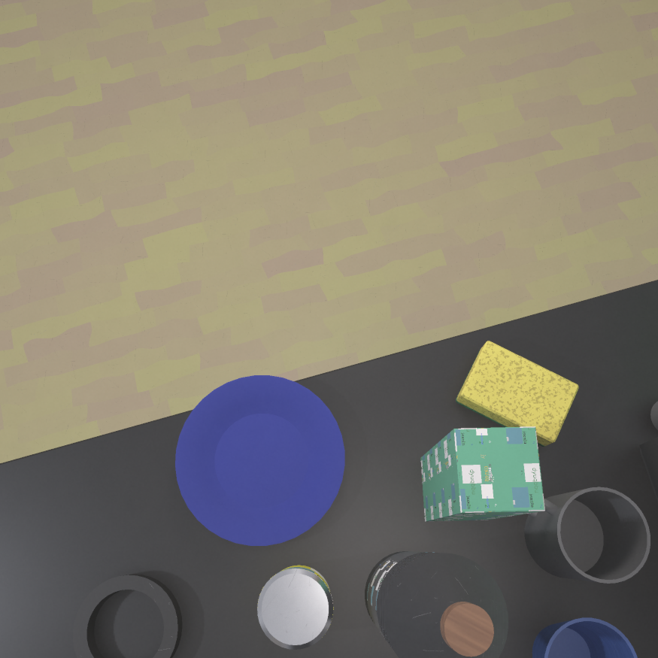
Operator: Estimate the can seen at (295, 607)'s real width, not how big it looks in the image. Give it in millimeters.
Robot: around 65 mm
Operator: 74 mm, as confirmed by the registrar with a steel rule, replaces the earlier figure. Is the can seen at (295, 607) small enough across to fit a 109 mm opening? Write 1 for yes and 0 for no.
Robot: 1
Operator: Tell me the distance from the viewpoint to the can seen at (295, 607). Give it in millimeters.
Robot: around 695 mm
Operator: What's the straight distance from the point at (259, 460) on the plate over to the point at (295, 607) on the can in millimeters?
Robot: around 215 mm
